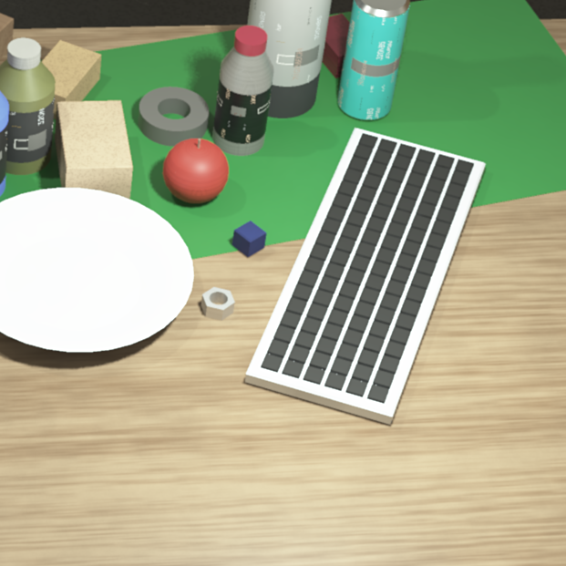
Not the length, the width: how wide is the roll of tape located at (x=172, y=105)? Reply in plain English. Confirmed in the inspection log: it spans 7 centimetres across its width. For the roll of tape located at (x=172, y=105), the width is 7 centimetres.
